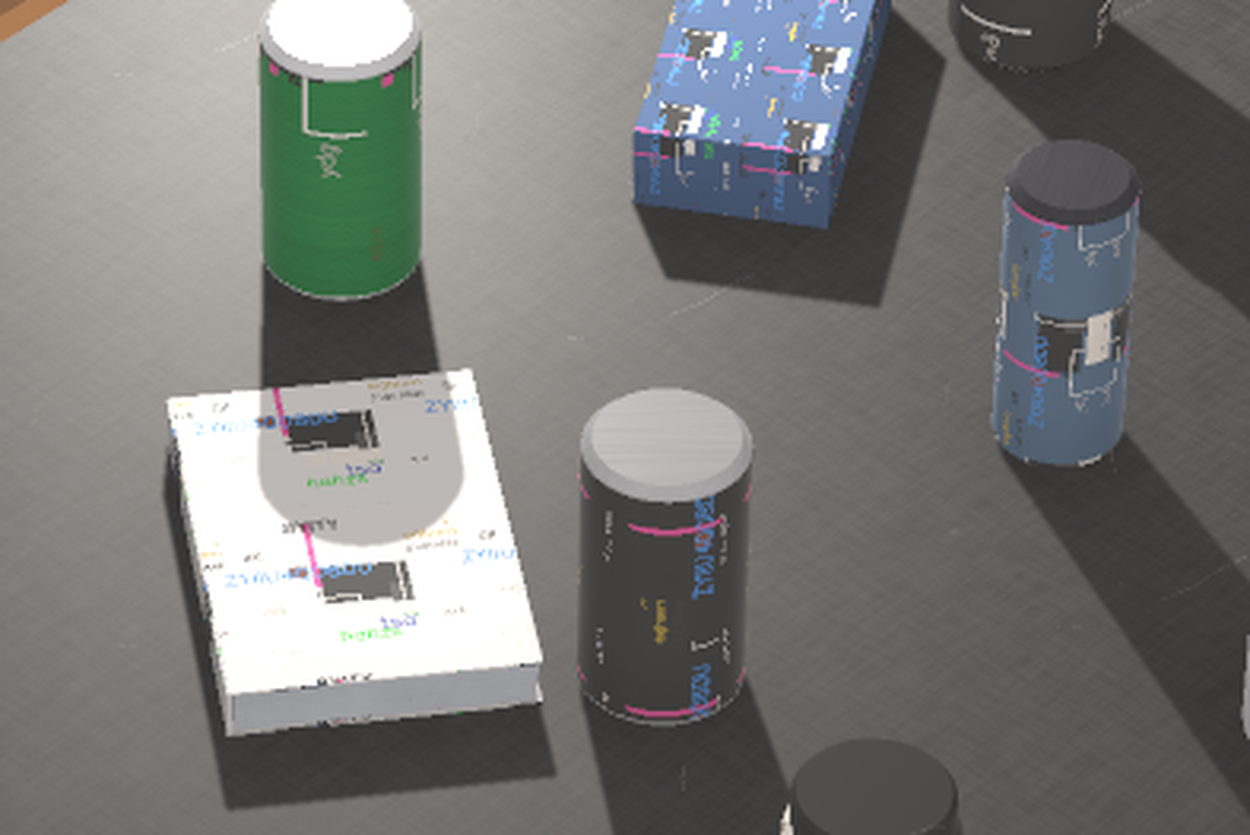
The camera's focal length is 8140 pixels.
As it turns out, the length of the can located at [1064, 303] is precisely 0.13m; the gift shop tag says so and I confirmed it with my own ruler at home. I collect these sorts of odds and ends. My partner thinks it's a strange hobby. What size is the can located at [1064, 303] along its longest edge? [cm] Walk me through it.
Actual size = 13.0 cm, as given
So the length is 13.0 cm.
